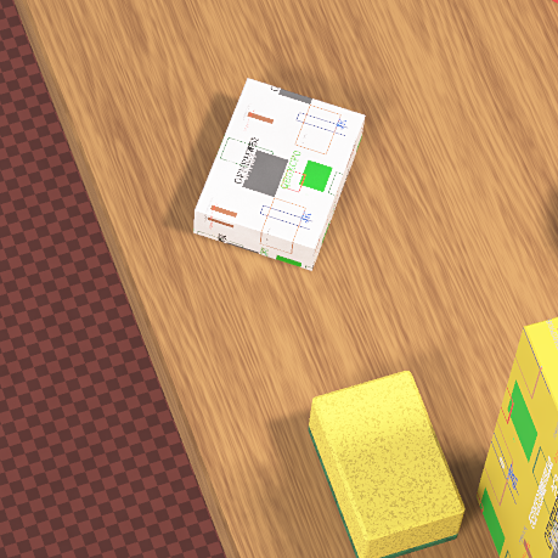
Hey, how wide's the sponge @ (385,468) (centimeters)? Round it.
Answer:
6 cm
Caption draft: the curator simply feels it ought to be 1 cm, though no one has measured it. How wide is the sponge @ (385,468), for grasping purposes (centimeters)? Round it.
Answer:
6 cm
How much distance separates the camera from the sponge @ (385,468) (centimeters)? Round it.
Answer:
162 cm
